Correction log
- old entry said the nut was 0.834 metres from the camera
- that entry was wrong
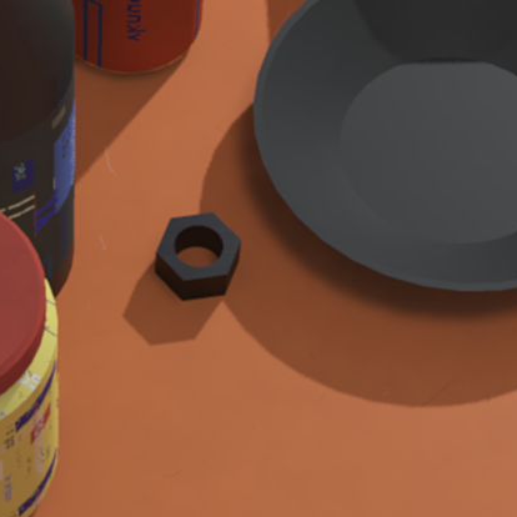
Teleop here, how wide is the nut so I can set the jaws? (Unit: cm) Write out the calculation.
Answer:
Distance from the camera ≈ 87.3 cm
Edges: (156, 256), (239, 256)
Size in the image = 239 - 156 = 83 px
Focal length ≈ 2570 px
Real size = distance from the camera × size in the image / focal length = 87.3 × 83 / 2570 = 2.8 cm
